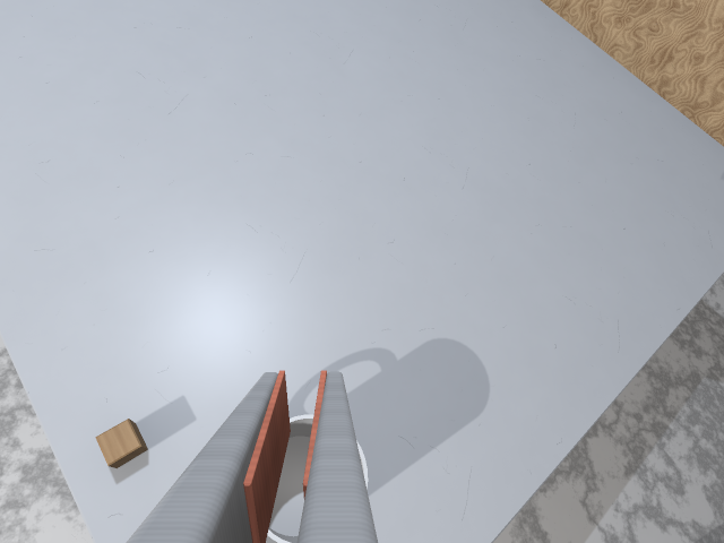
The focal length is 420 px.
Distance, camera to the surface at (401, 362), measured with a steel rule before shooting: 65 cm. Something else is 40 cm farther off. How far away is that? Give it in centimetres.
105 cm
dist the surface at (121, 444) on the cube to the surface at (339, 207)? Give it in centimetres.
49.1 cm
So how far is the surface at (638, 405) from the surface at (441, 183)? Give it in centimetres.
161.3 cm
